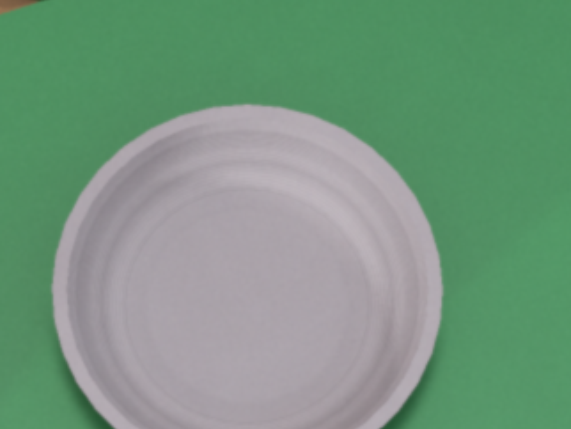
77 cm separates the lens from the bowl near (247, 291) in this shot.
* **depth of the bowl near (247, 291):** 77 cm
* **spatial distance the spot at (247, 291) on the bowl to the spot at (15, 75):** 7.2 cm
